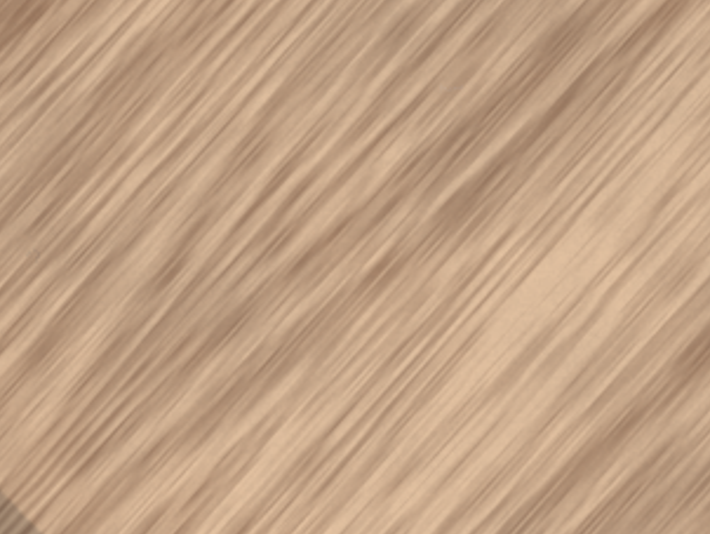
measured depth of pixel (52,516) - 8.4 inches.
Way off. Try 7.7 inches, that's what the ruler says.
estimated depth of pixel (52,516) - 7.7 inches.
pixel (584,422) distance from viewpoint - 7.7 inches.
